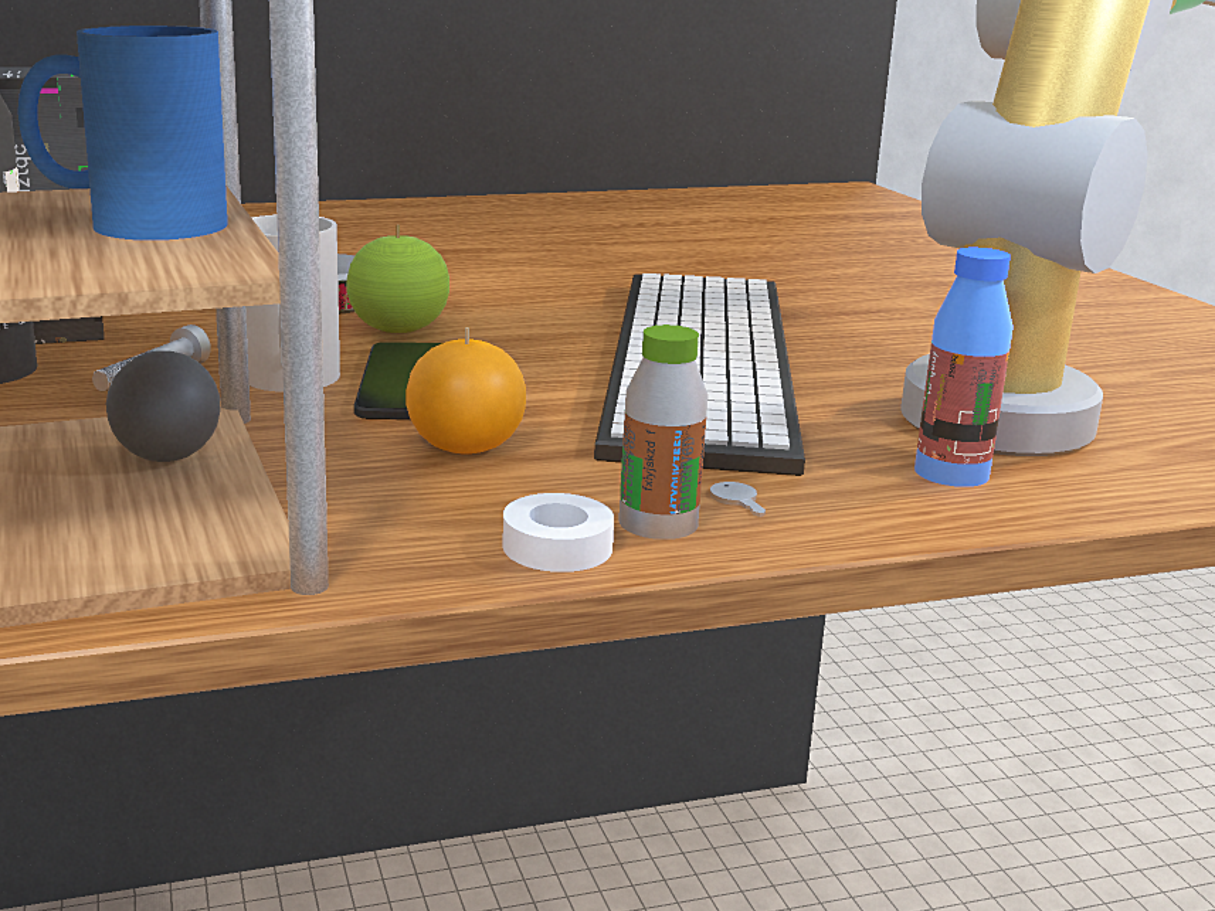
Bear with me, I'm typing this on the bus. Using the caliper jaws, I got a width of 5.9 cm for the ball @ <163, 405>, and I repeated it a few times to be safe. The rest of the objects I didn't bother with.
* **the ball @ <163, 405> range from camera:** 71 cm.
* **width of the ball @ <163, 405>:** 5.9 cm.
